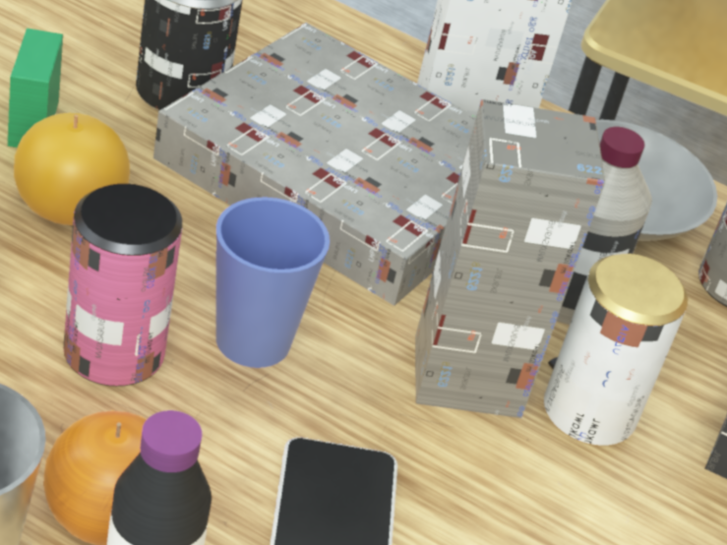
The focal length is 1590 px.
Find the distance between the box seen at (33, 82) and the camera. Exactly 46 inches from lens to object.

46 inches

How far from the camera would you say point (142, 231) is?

approximately 38.5 inches

